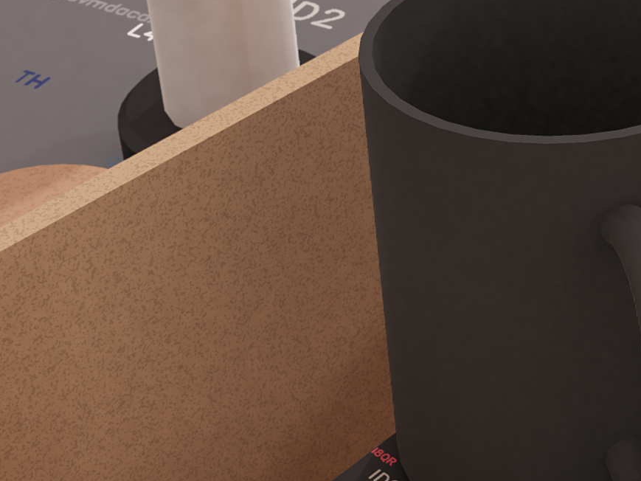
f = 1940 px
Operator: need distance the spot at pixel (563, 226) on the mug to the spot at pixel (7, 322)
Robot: 14.5 cm
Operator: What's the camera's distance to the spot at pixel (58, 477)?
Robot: 50.8 cm
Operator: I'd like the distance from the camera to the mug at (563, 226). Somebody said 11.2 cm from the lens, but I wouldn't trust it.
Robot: 40.6 cm
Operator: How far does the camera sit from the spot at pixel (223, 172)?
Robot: 50.3 cm
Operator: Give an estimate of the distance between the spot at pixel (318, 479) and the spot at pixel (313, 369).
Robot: 4.2 cm
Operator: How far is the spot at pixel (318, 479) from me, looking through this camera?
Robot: 58.4 cm
